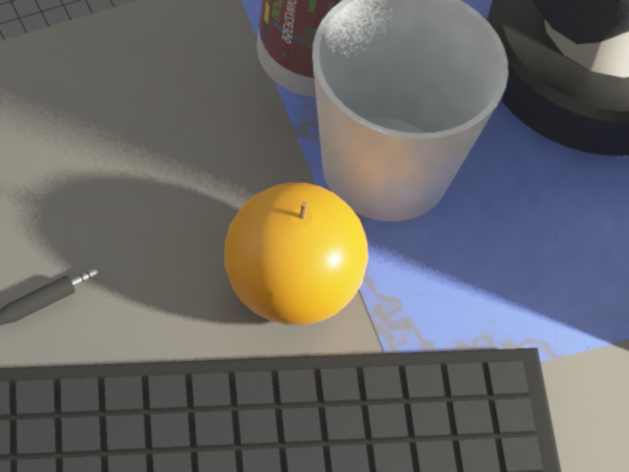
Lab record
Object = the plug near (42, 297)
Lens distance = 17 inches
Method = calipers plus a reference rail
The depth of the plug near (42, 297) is 17 inches.
